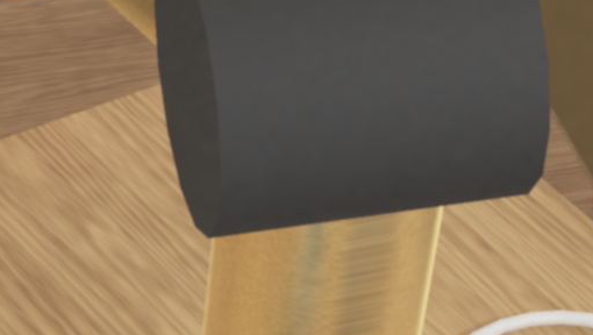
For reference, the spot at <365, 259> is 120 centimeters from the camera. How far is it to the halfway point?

60 centimeters

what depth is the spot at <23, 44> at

261 centimeters

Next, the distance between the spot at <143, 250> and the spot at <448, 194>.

61 centimeters

